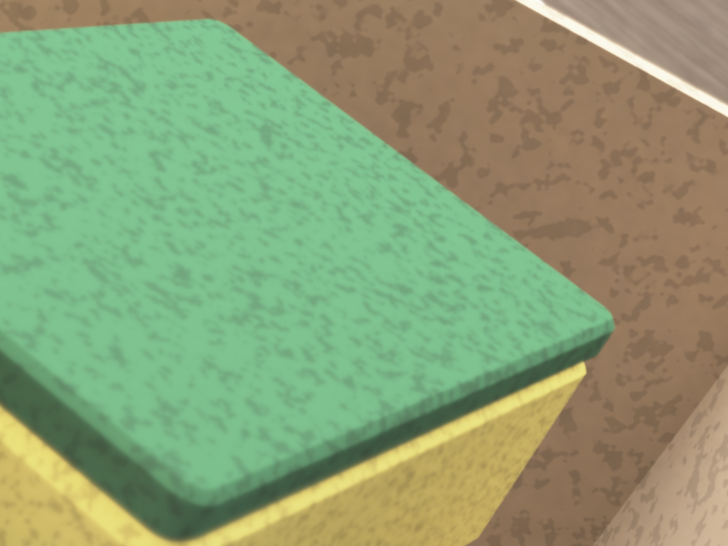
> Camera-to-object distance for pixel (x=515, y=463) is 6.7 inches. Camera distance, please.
6.7 inches.
